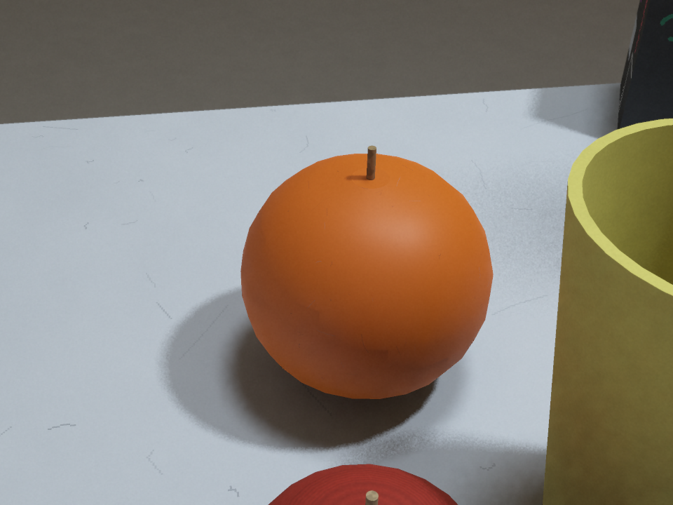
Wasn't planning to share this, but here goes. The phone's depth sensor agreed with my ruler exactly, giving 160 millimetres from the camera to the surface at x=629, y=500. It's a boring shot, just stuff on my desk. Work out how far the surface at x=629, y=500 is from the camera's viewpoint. 160 millimetres
